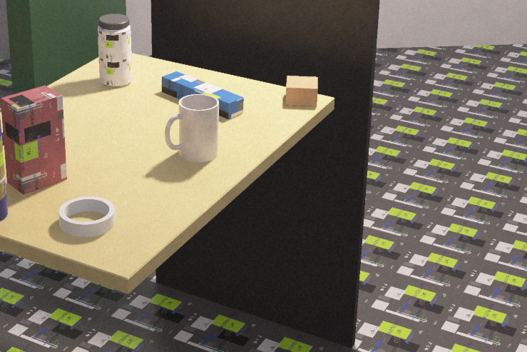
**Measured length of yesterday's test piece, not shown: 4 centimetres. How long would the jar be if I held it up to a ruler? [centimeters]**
16

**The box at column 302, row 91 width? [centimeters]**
6

